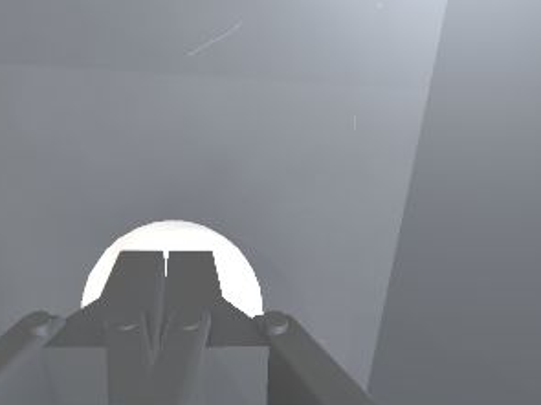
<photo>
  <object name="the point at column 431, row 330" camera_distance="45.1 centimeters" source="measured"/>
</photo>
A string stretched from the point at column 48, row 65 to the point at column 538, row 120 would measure 25.9 centimeters.
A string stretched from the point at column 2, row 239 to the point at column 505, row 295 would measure 29.9 centimeters.
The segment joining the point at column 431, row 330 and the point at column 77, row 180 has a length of 23.5 centimeters.
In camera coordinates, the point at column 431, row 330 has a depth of 45.1 centimeters.
